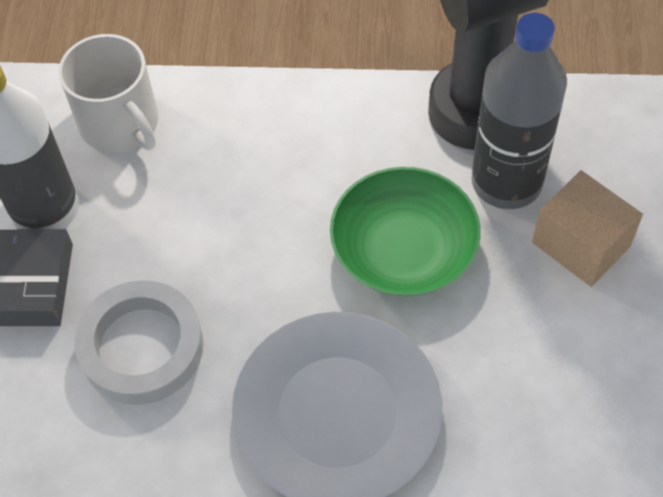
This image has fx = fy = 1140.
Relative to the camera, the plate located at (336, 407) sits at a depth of 98 cm.
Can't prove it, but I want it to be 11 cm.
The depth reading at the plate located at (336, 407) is 98 cm.
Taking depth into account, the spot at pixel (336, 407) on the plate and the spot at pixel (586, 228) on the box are 27 cm apart.
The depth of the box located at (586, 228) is 100 cm.
